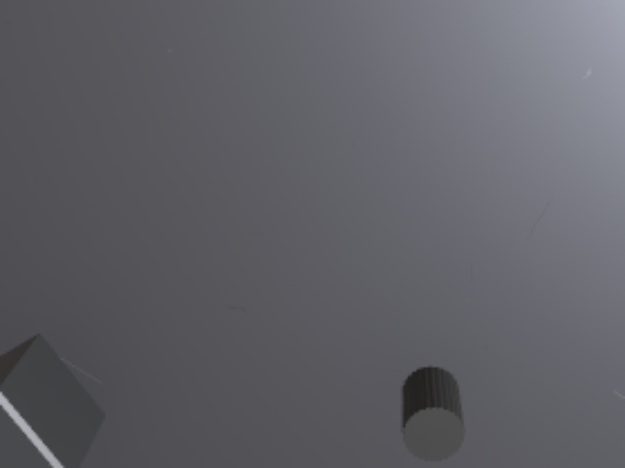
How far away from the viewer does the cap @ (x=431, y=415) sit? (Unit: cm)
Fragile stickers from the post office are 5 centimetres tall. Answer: 26 centimetres.
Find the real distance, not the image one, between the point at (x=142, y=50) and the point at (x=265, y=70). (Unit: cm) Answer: 3 centimetres.
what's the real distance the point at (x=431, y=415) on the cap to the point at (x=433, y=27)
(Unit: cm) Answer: 11 centimetres.
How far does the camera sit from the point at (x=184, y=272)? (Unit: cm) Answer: 27 centimetres.
